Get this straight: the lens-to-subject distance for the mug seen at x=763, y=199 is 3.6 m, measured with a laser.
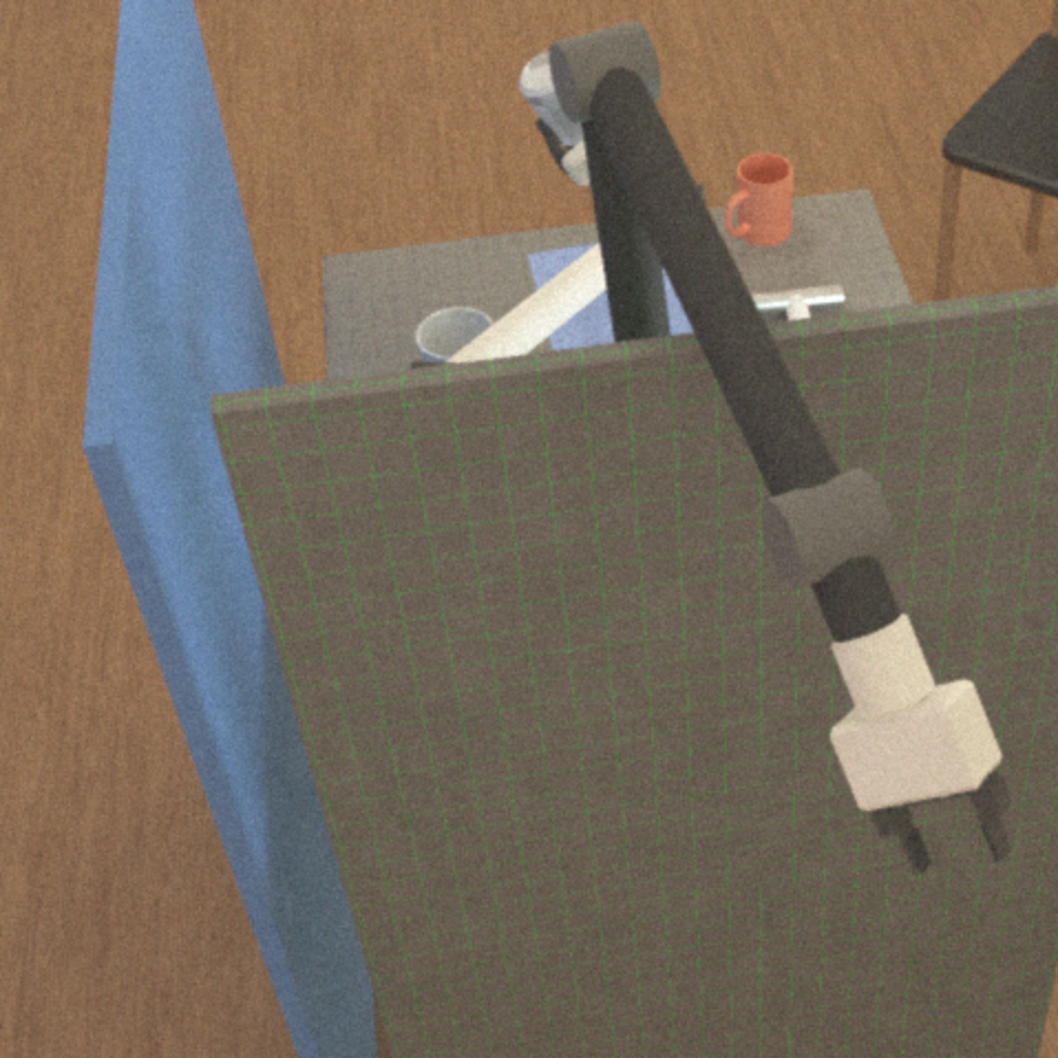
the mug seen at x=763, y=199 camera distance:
3.6 m
